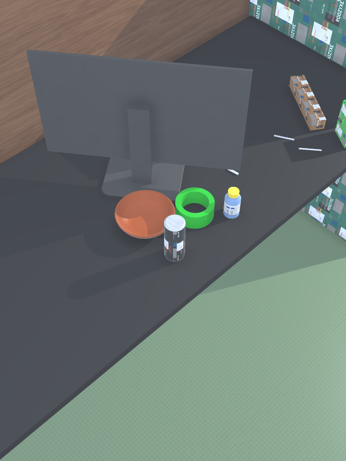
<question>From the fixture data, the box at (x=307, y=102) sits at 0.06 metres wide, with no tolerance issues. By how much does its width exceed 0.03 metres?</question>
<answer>0.03 metres</answer>
